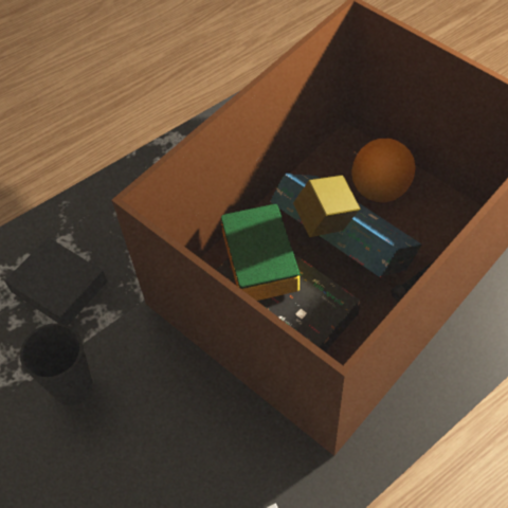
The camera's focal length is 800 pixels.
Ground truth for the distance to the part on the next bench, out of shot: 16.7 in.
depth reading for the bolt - 38.8 in
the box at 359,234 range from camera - 37 in
